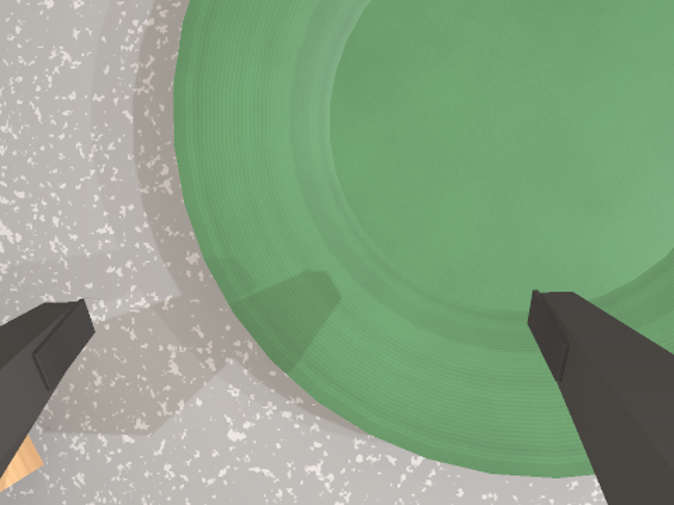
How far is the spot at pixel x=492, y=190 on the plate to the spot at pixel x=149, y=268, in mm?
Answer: The vector from the spot at pixel x=492, y=190 on the plate to the spot at pixel x=149, y=268 has a length of 101 millimetres.
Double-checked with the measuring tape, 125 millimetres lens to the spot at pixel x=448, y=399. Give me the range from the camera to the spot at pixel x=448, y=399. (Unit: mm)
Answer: Seen from the camera, the spot at pixel x=448, y=399 lies at a depth of 125 millimetres.
